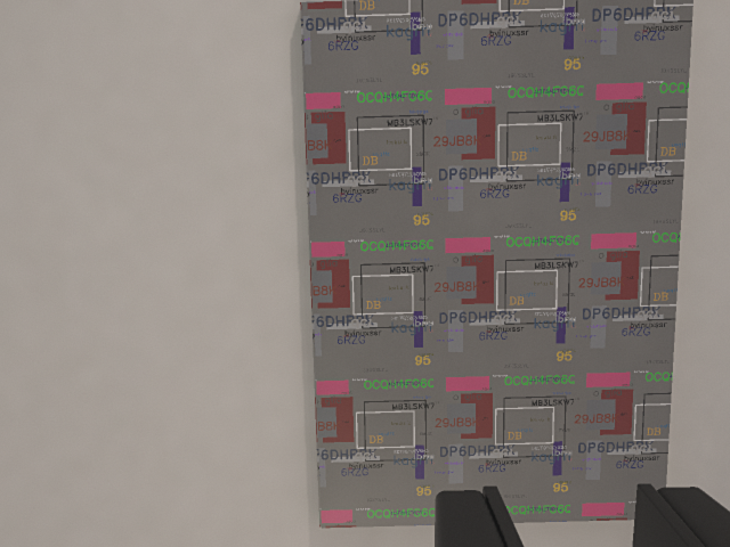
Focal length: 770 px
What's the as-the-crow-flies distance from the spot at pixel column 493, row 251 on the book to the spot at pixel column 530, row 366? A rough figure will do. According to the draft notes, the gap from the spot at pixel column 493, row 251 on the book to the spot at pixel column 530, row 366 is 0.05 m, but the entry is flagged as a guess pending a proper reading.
About 0.06 m.

